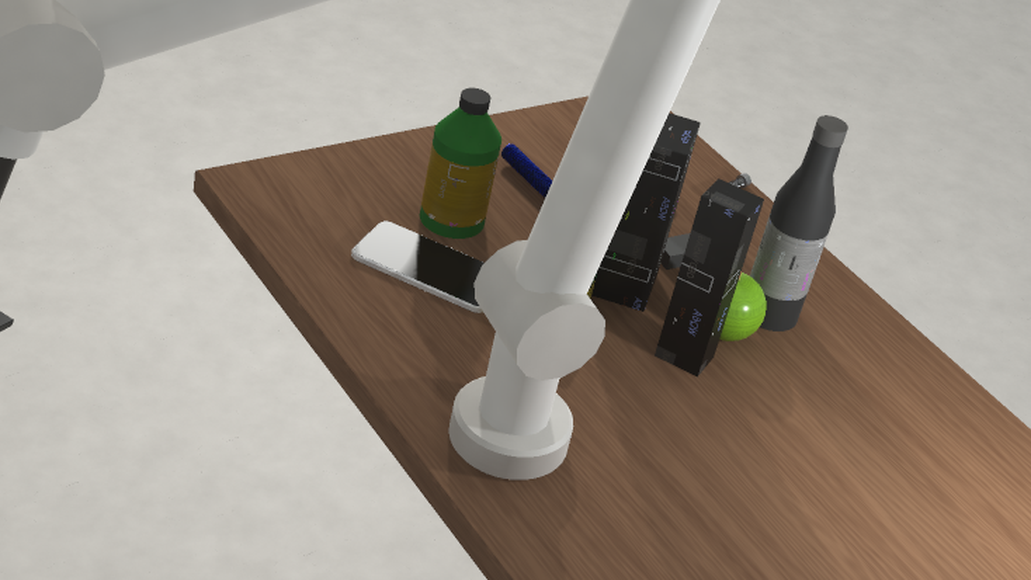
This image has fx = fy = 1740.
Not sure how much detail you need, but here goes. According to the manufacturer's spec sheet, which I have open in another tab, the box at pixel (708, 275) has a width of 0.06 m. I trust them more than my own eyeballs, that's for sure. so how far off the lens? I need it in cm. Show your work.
Physical size ≈ 6.0 cm, as given
Edges: (679, 268), (734, 286)
Apparent size = √((734 - 679)² + (286 - 268)²) = 58 px
Distance = focal length · physical size / apparent size = 1740 · 6.0 / 58 = 180.0 cm
